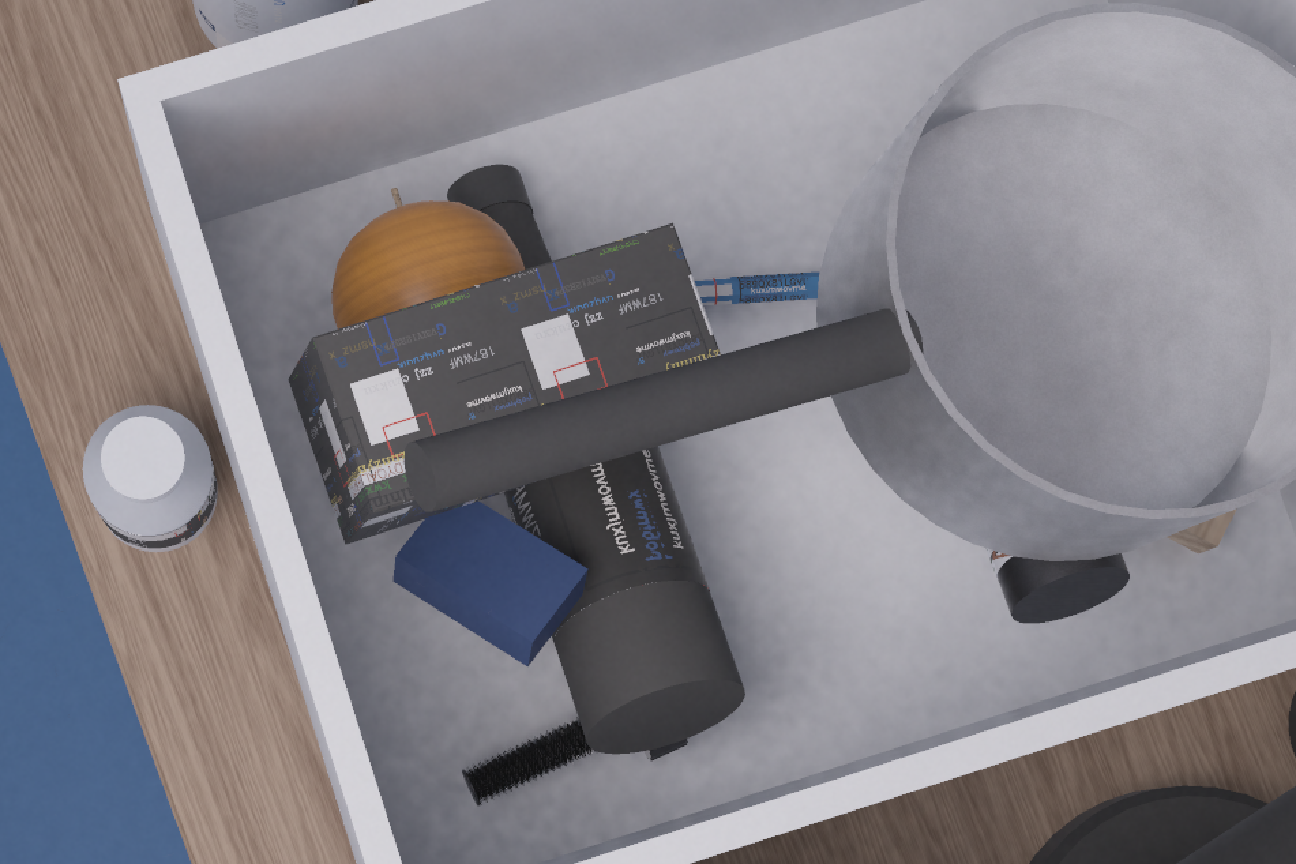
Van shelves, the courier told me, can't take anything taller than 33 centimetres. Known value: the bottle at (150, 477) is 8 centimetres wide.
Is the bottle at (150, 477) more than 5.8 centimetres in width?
Yes
